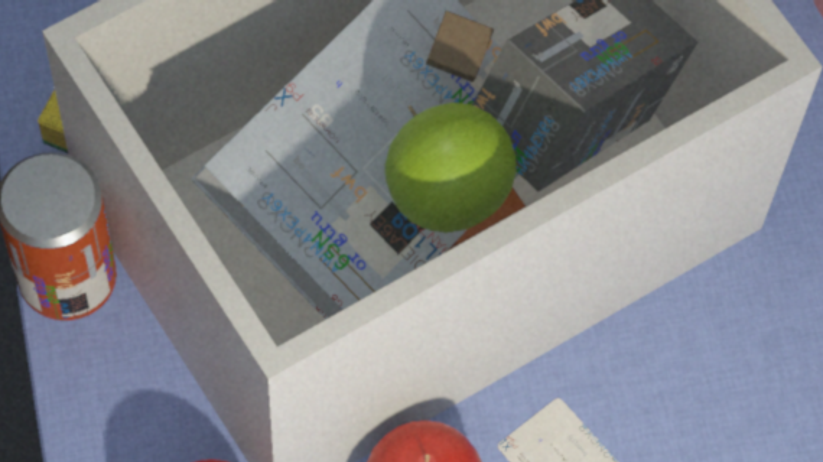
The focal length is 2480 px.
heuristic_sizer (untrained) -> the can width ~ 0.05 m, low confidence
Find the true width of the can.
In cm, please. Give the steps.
Depth ≈ 154.7 cm
Edges: (7, 249), (107, 224)
Apparent size = √((107 − 7)² + (249 − 224)²) = 103 px
Real size = depth × apparent size / focal length = 154.7 × 103 / 2480 = 6.4 cm
